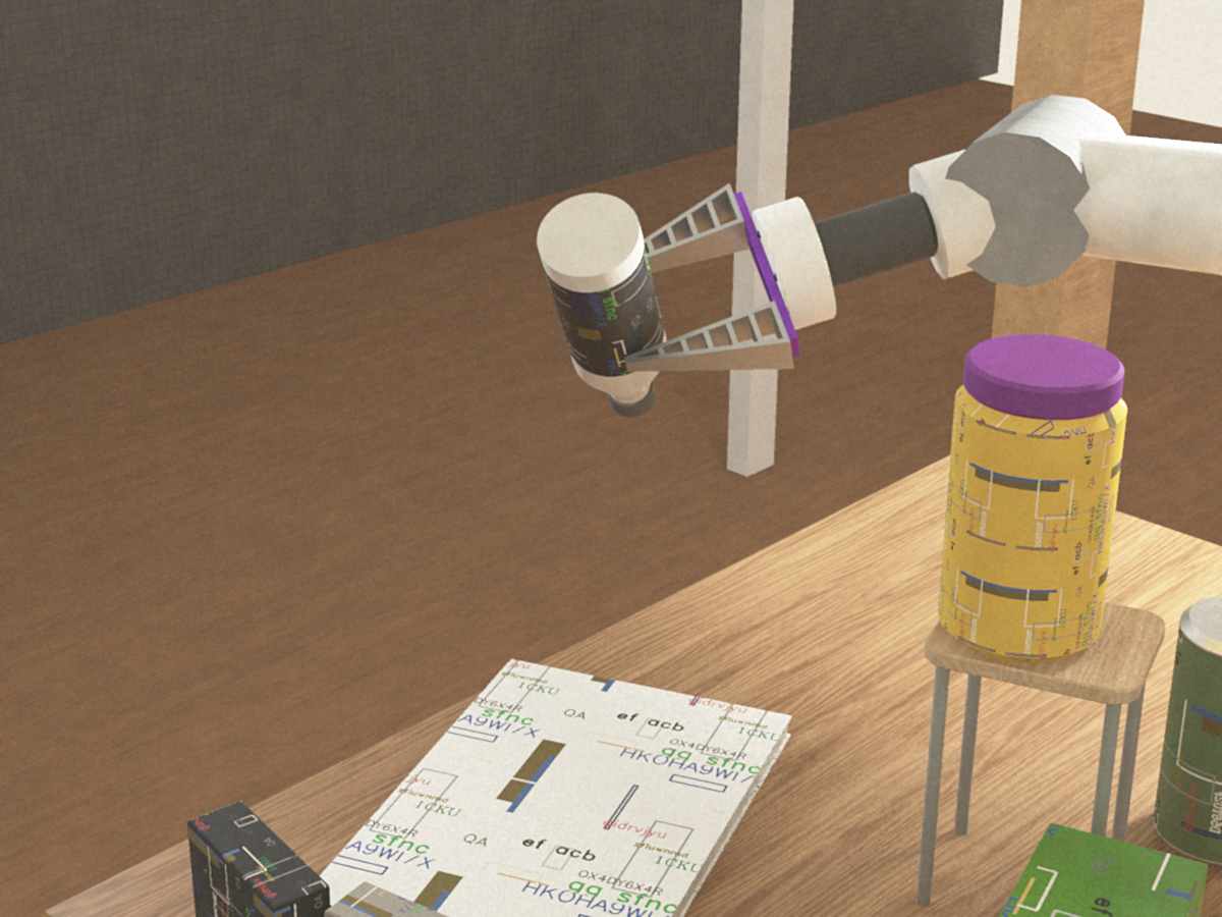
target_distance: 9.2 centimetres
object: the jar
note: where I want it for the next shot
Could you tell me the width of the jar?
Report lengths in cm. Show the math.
Depth ≈ 90.4 cm
Edge pixels: (948, 489), (1114, 507)
Span in the image = sqrt((1114 - 948)^2 + (507 - 489)^2) = 167 px
Focal length ≈ 2070 px
Actual span = depth * span in the image / focal length = 90.4 * 167 / 2070 = 7.3 cm
